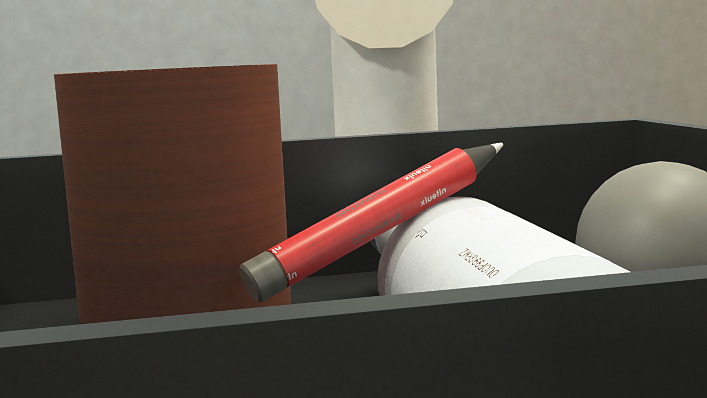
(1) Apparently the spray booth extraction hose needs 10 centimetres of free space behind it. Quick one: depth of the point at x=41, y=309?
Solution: 39.9 centimetres
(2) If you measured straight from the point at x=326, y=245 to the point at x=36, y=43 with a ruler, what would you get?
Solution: 323.8 centimetres
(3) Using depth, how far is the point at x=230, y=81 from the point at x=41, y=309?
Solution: 18.2 centimetres
